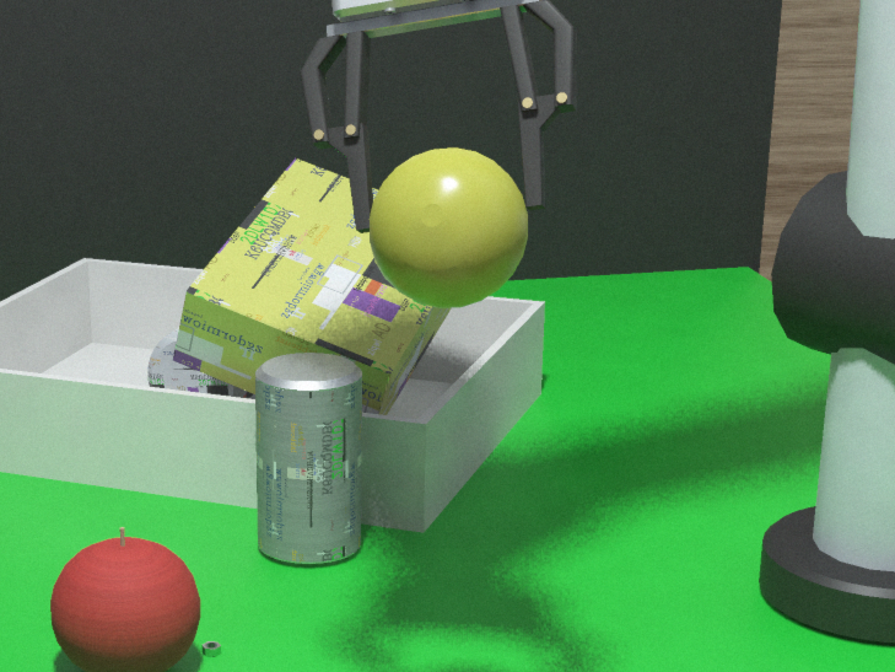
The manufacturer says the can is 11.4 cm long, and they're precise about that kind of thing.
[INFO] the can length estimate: 11.4 cm.
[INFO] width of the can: 5.5 cm.
